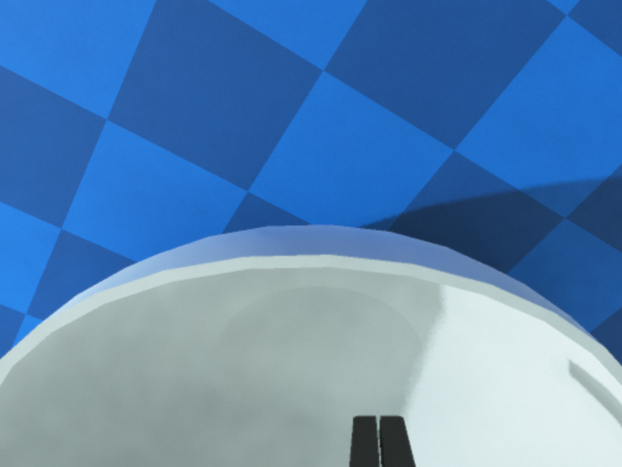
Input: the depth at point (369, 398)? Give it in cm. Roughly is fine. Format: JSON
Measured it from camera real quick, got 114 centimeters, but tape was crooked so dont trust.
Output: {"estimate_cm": 21}
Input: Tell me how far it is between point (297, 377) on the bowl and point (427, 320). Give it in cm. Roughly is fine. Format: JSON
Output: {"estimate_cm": 6}
